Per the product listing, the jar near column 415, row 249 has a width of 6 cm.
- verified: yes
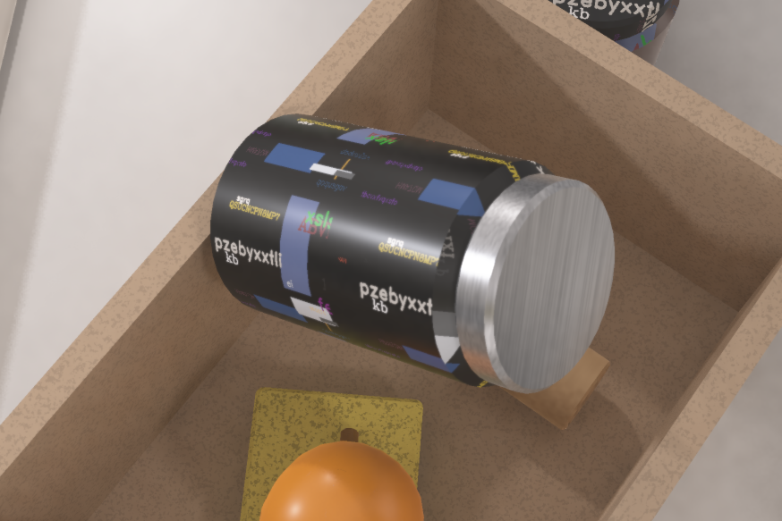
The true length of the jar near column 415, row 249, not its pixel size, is 12 cm.
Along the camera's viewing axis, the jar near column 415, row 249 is 33 cm out.
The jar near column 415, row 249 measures 6 cm across.
